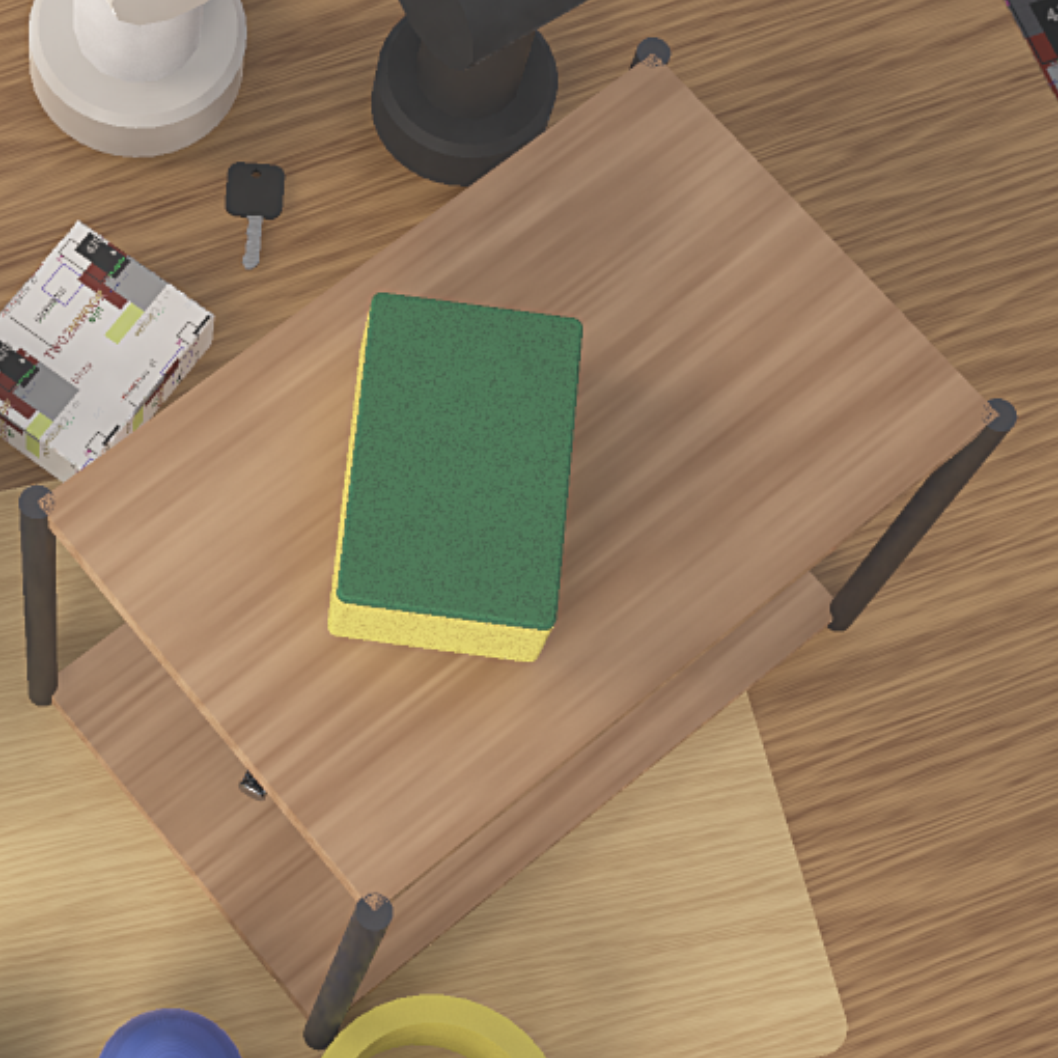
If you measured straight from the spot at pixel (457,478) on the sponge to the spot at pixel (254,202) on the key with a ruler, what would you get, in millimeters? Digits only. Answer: 344
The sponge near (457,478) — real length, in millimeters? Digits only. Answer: 112
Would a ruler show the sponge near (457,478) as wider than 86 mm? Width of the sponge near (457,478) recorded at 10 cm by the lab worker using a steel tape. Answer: yep
